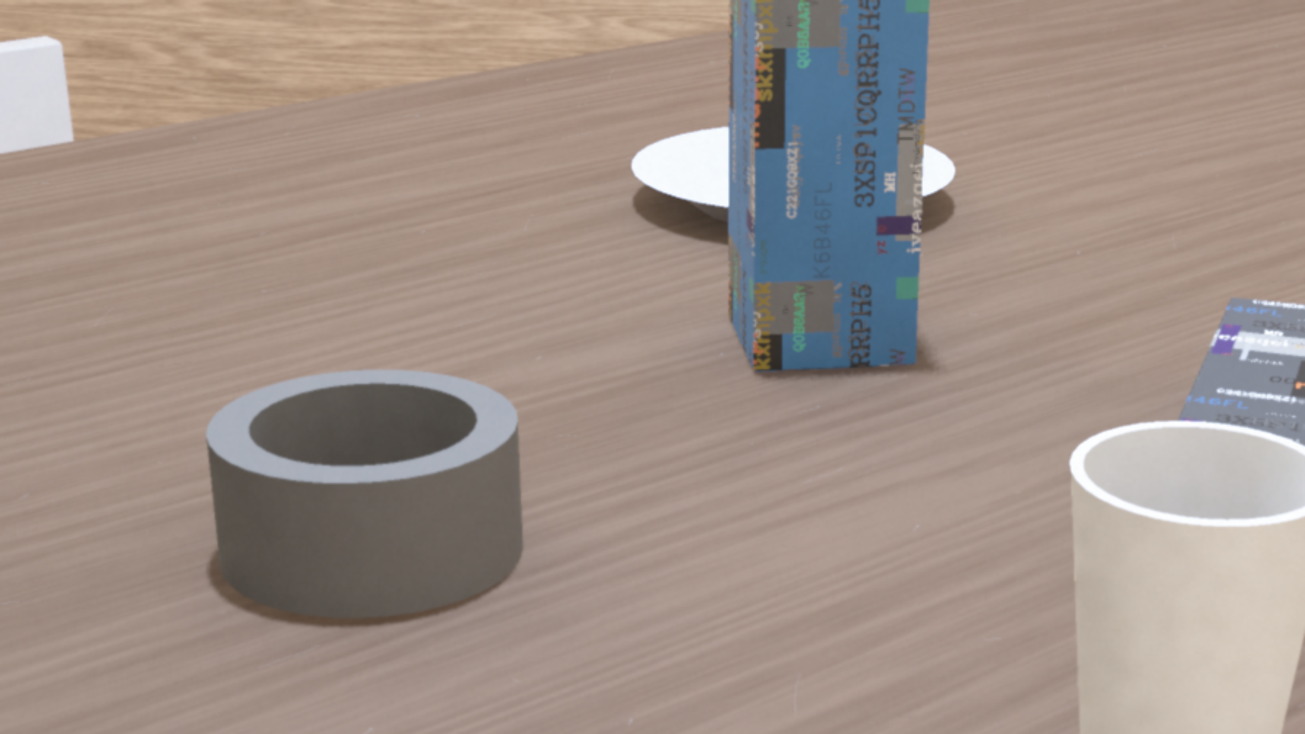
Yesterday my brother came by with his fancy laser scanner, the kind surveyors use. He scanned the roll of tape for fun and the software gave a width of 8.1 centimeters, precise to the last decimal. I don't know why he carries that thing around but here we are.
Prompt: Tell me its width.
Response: 8.1 centimeters

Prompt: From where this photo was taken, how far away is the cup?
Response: 47 centimeters

